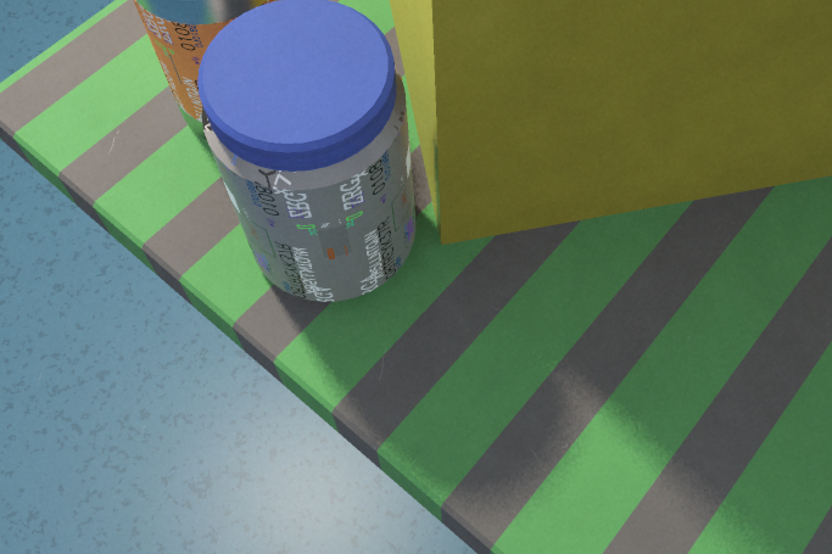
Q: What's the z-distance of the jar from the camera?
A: approx. 30.1 cm
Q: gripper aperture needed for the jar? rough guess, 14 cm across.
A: approx. 6.5 cm
